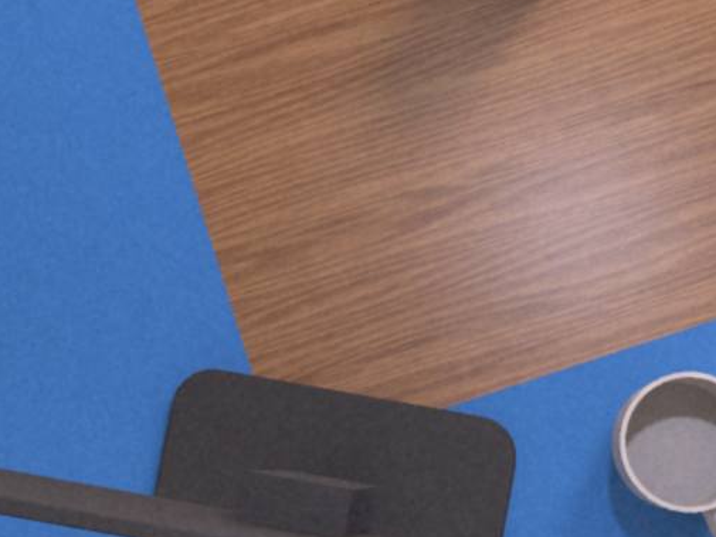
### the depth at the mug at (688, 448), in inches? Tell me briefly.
Roughly 53 inches.

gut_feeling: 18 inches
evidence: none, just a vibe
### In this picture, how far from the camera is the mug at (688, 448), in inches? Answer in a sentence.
That's 53 inches.

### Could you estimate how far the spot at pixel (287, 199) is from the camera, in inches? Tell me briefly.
55 inches, roughly.

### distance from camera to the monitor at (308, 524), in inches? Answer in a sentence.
I'd say 43 inches.

